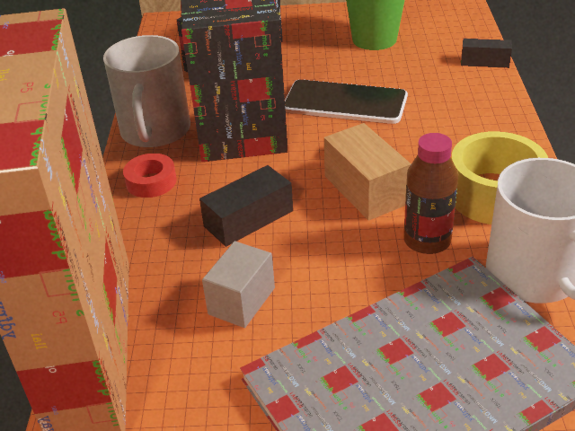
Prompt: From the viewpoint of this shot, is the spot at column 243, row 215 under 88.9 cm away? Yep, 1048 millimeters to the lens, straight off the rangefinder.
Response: No

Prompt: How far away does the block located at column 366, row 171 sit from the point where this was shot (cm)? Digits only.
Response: 105.4

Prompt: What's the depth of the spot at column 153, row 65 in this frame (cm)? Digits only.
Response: 127.3

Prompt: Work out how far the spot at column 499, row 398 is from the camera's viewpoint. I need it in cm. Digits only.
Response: 82.8

